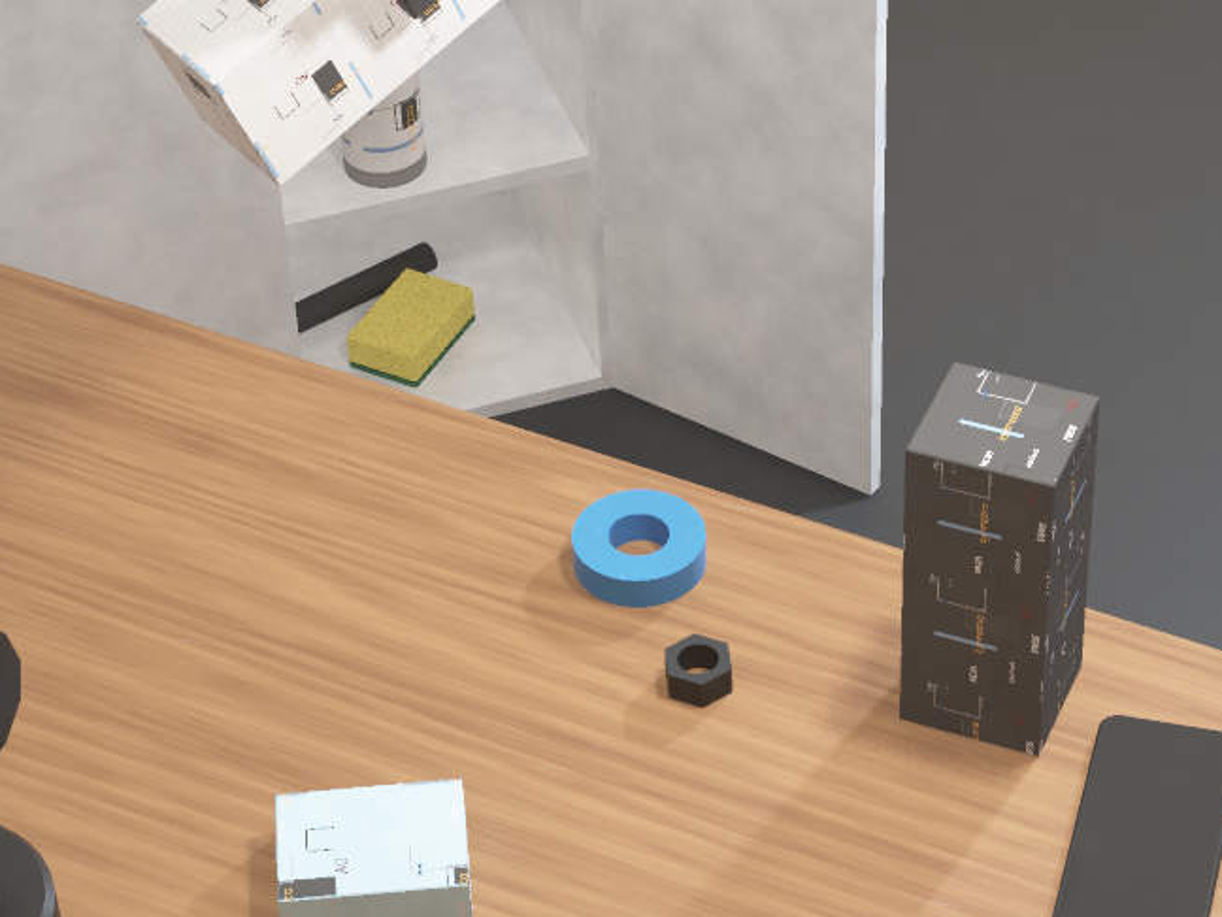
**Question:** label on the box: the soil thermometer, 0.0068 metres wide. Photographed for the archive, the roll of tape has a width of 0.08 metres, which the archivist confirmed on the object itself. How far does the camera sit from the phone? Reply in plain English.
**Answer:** The z-distance from the camera to the phone is 2.13 metres.

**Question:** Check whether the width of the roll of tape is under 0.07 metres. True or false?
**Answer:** false

